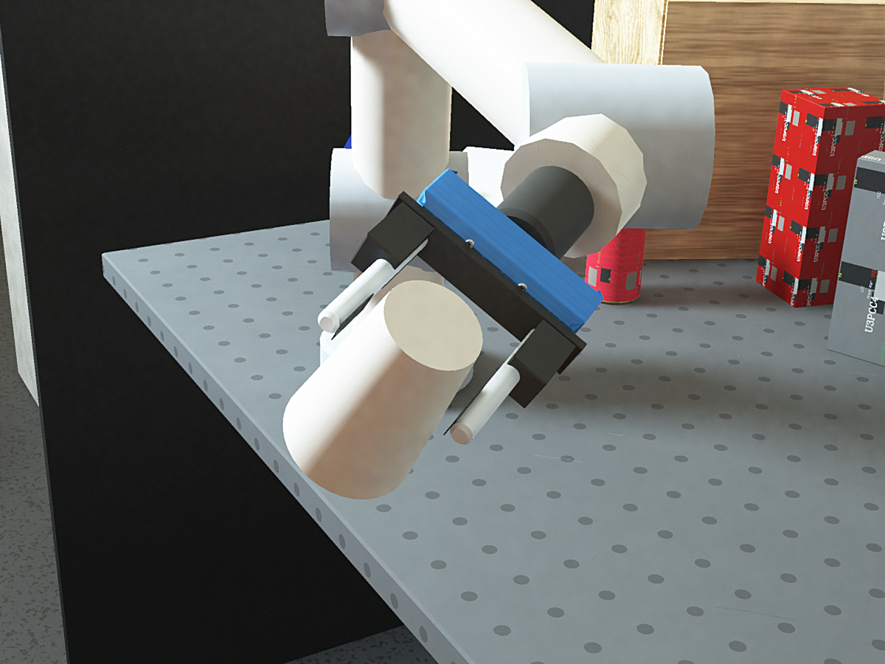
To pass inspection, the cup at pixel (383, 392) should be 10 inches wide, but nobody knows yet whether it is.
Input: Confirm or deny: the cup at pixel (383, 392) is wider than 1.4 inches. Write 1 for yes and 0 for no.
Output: 1
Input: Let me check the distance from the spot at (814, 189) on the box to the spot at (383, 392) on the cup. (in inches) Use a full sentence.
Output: The spot at (814, 189) on the box and the spot at (383, 392) on the cup are 29.2 inches apart.
